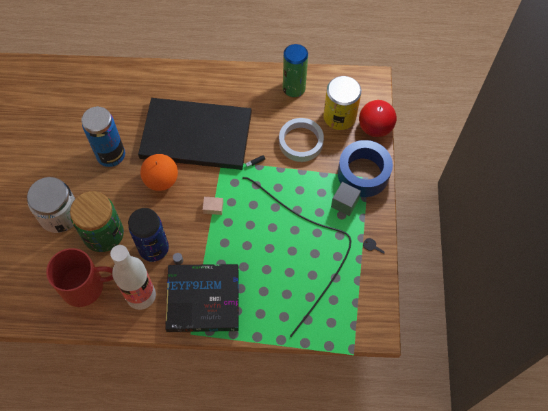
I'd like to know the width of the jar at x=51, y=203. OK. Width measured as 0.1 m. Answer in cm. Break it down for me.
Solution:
Actual size = 10.0 cm (from the question)
There's nothing to calculate: the width is 10.0 cm.
